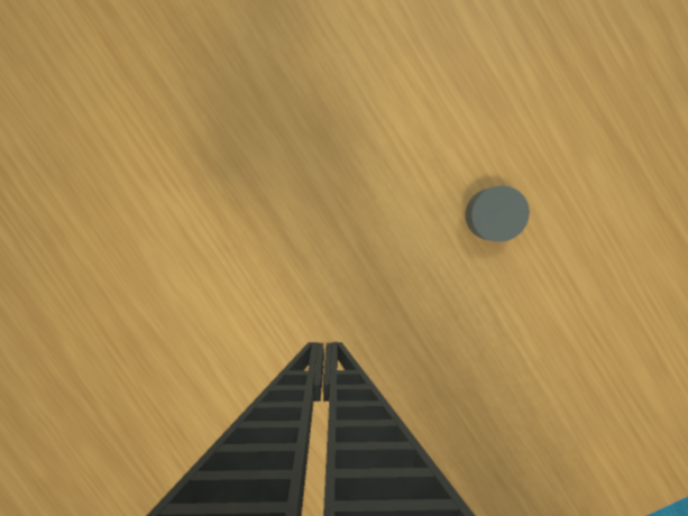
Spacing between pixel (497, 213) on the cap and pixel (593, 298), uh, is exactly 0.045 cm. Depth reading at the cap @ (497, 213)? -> Roughly 21 cm
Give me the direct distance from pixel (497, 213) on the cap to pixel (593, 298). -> 0.045 cm can't be right. It looks like about 9 cm.
